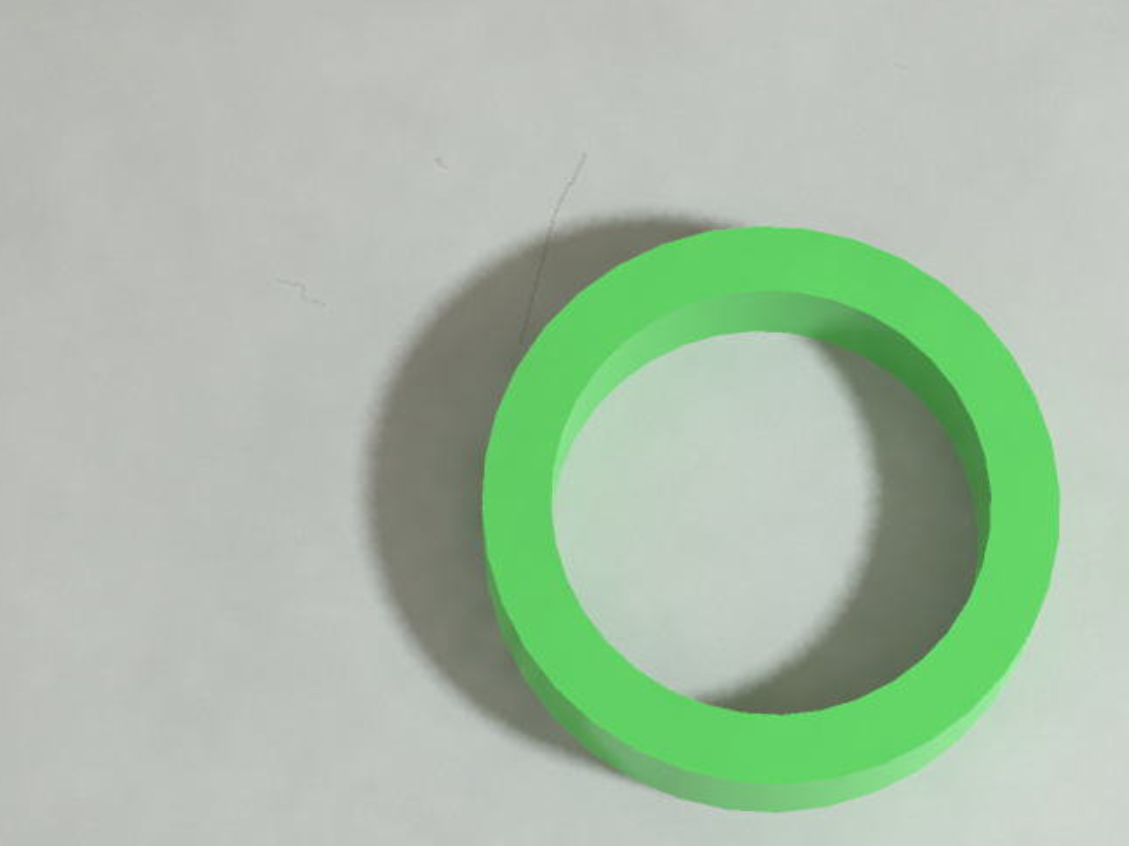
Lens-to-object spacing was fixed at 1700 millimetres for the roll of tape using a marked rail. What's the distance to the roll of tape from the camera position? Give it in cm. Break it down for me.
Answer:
Distance from the camera ≈ 170.0 cm, as given
No estimate is needed, so the answer is 170.0 cm.
